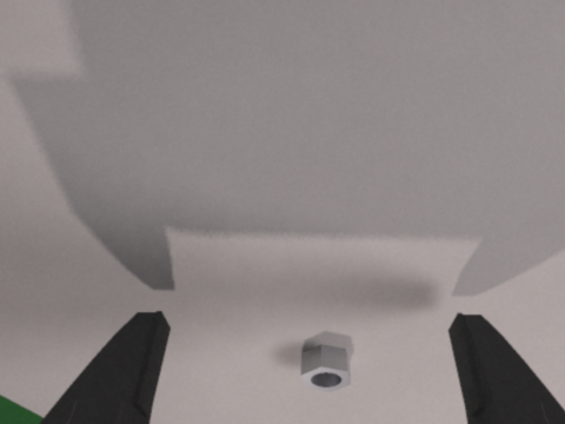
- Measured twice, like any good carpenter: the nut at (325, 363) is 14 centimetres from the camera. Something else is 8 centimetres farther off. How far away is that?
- 22 centimetres
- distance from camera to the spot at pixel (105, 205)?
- 10.8 centimetres
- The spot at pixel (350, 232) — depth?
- 10.9 centimetres
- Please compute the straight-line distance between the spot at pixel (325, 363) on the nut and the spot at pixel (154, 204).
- 7.7 centimetres
